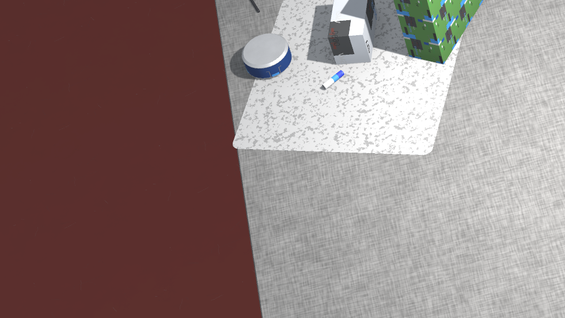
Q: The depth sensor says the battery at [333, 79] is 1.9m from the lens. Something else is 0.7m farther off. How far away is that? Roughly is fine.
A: 2.6m
